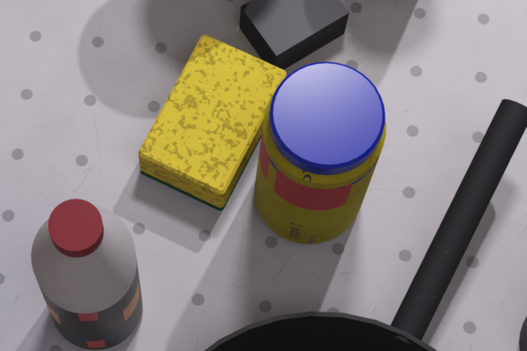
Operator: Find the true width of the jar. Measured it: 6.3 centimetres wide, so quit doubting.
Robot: 6.3 centimetres.
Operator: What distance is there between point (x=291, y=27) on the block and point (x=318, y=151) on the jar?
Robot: About 16 centimetres.
